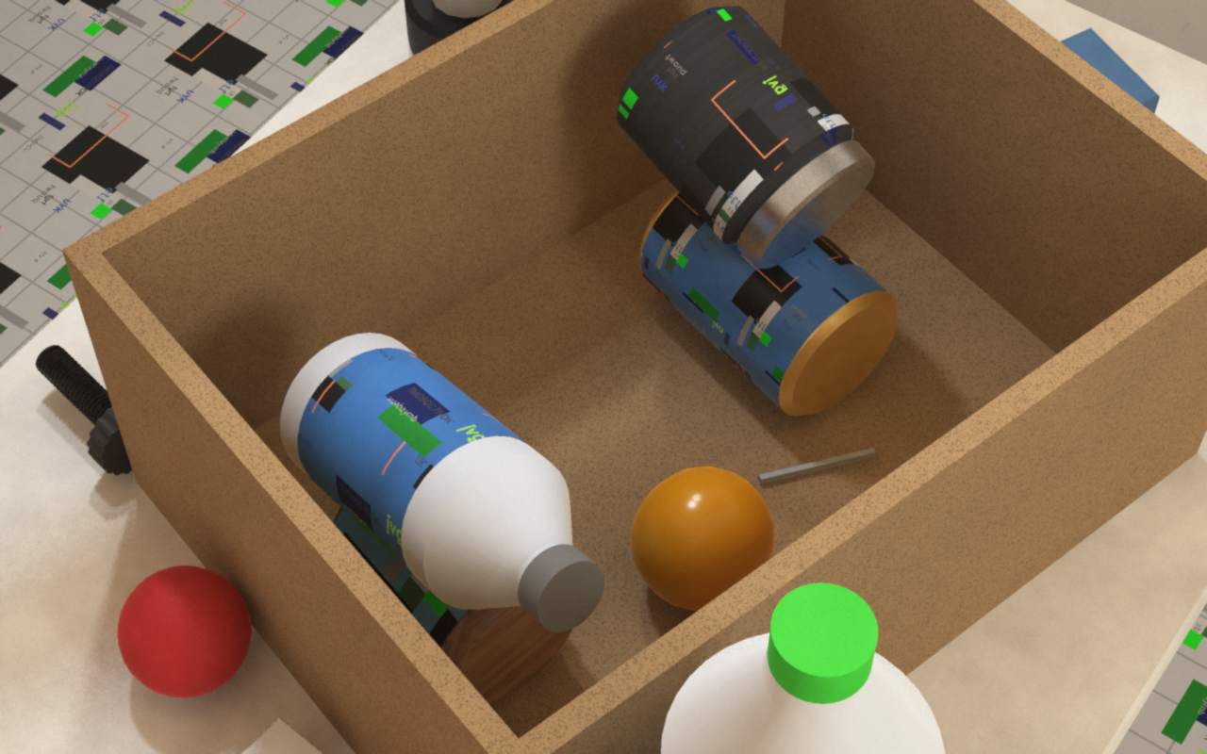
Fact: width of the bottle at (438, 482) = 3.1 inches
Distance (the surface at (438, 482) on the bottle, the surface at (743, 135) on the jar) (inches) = 10.7
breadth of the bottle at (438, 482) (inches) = 3.1
